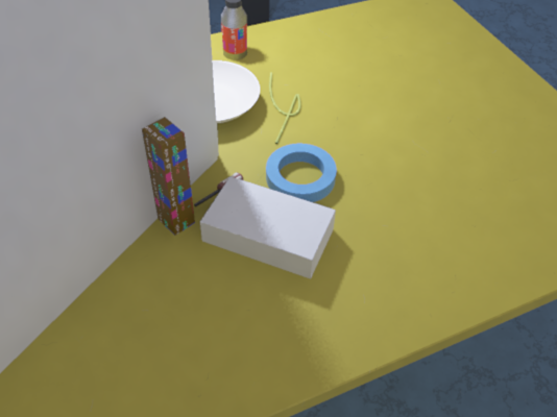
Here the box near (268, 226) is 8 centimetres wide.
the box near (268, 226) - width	8 centimetres
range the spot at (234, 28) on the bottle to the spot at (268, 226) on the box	35 centimetres
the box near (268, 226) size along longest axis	13 centimetres
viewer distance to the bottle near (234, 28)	92 centimetres
